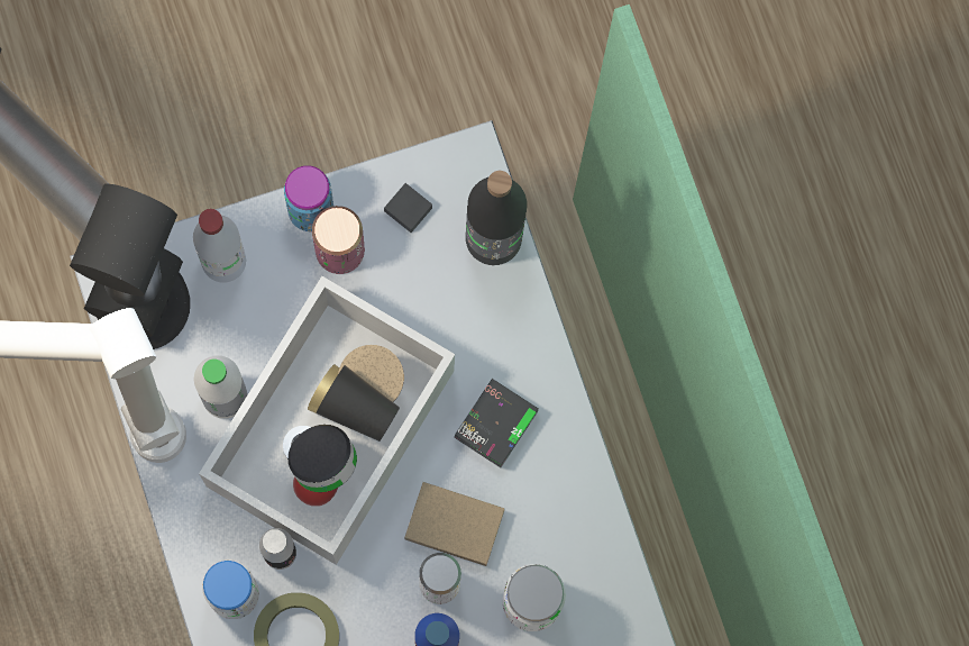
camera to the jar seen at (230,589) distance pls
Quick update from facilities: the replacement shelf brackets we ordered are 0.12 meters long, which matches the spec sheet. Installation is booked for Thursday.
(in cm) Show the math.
True size ≈ 6.5 cm
Endpoints: (209, 605), (251, 574)
Size in pixels = √((251 − 209)² + (605 − 574)²) = 52 px
Focal length ≈ 2720 px
Depth = focal length × true size ÷ size in pixels = 2720 × 6.5 ÷ 52 = 340.0 cm
